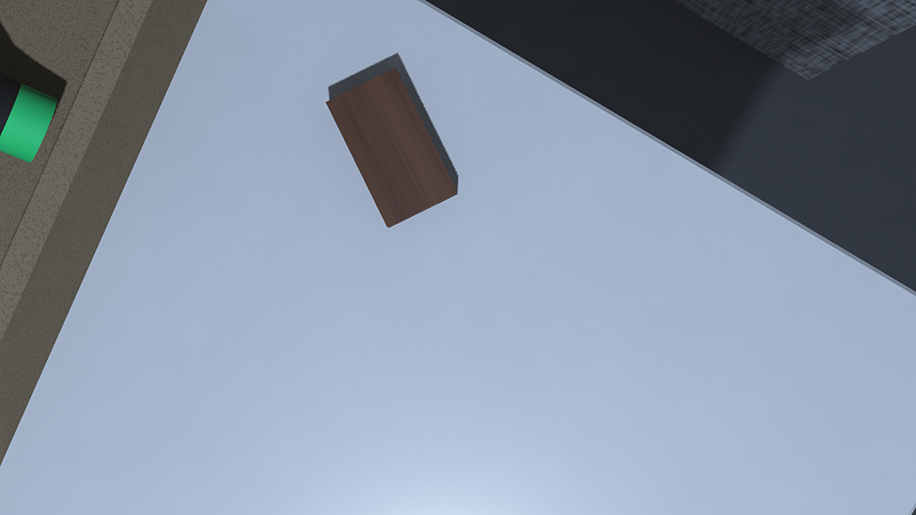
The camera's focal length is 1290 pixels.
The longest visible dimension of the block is 61 millimetres.
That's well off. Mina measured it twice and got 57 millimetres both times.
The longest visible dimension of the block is 57 millimetres.
